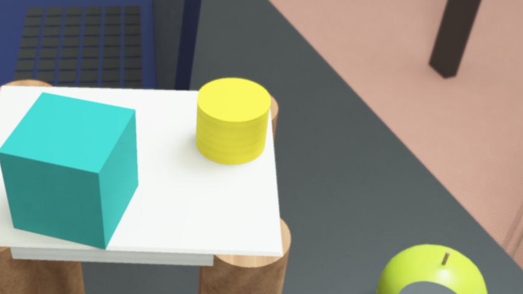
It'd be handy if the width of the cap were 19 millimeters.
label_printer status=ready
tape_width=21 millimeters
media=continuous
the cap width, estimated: 26 millimeters
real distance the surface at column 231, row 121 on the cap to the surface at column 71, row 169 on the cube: 67 millimeters
